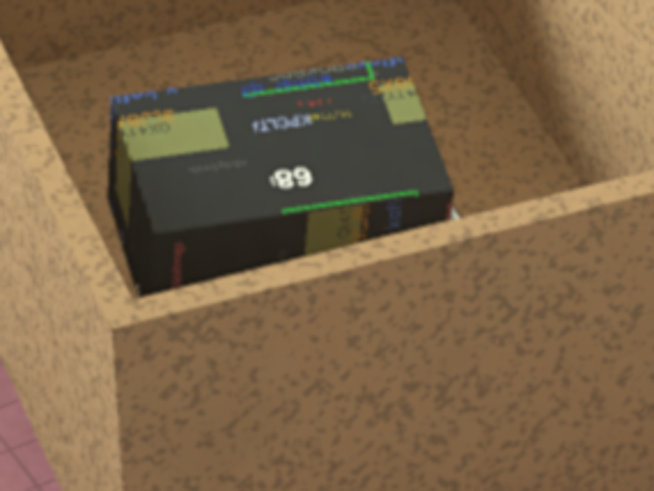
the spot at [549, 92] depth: 6 feet
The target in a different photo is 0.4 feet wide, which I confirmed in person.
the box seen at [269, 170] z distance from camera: 5.3 feet
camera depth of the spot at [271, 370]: 5 feet
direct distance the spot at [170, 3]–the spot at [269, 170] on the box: 1 foot
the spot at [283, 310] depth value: 5 feet
